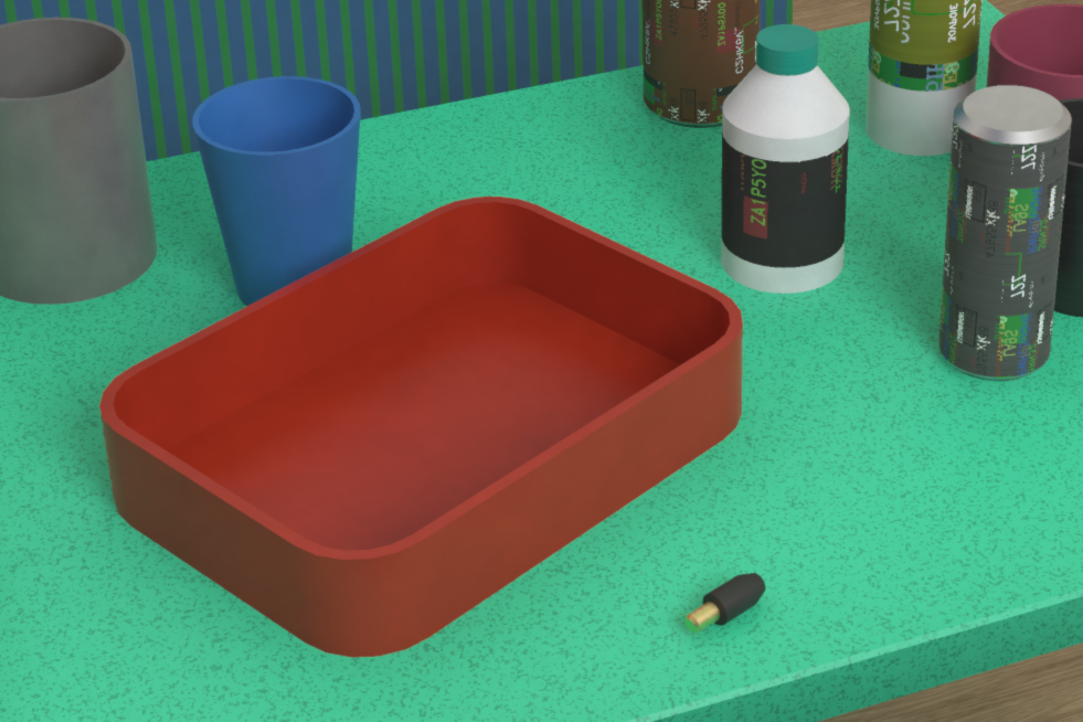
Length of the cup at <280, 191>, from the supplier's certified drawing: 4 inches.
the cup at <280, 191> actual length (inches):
4
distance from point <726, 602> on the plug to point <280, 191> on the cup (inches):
12.3
